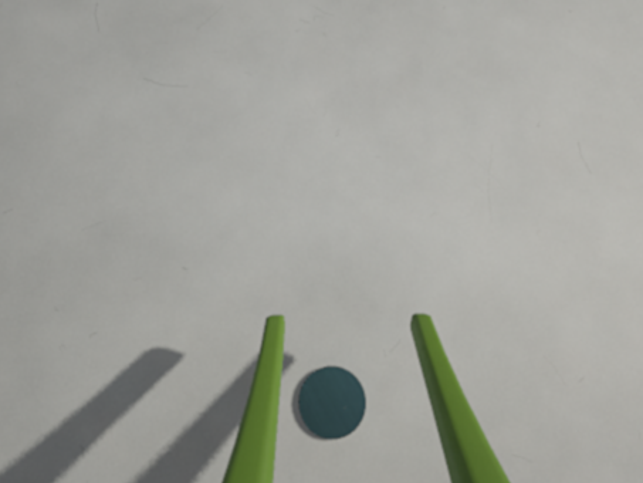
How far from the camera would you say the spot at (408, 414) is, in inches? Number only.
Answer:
5.9
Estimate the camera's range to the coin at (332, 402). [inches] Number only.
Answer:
5.8
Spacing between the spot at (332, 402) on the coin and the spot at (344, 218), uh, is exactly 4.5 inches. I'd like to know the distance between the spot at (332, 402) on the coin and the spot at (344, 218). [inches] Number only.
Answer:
4.5
